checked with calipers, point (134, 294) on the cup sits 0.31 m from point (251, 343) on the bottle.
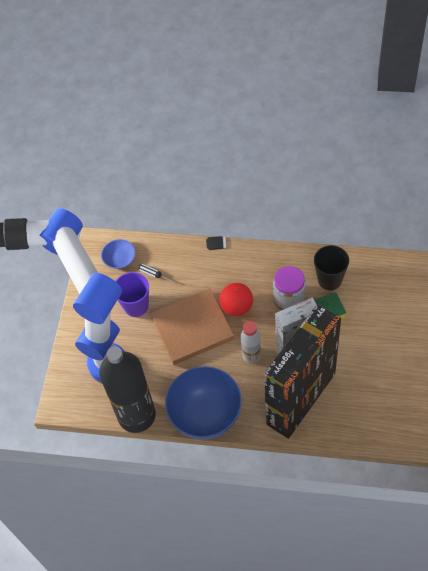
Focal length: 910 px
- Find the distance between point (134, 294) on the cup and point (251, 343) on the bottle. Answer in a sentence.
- I get 0.31 m.
